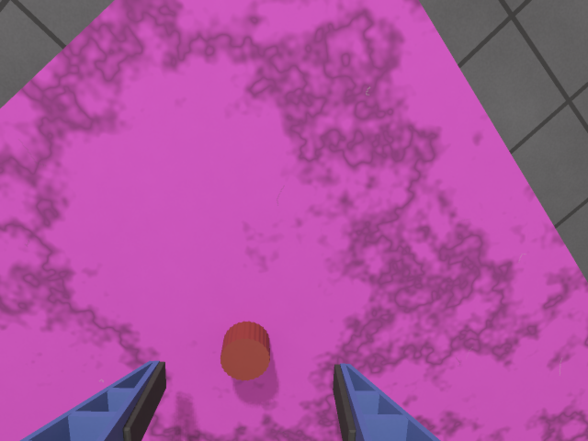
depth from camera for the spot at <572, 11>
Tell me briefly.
About 0.13 metres.
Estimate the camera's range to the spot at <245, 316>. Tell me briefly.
Roughly 0.15 metres from the viewpoint.
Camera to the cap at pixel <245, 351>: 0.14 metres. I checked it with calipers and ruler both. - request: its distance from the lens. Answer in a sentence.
The depth is 0.14 metres.
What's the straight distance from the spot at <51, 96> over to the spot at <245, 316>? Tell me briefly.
0.1 metres
